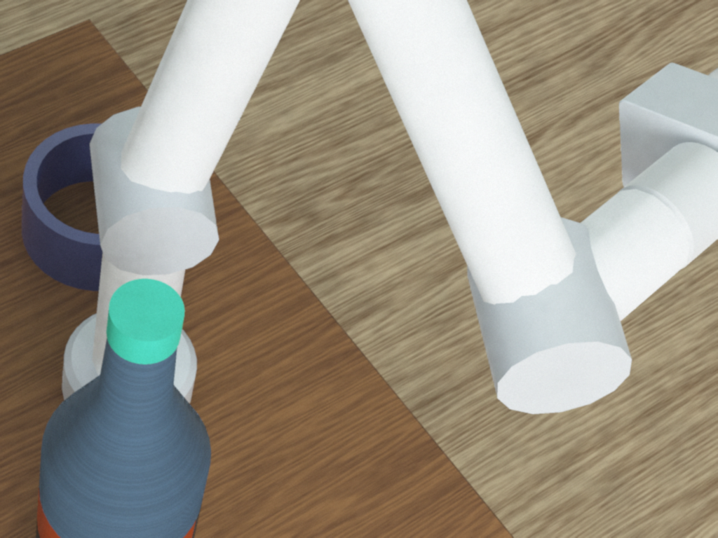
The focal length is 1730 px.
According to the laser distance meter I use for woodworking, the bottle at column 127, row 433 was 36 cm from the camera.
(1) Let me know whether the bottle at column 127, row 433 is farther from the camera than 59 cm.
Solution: no
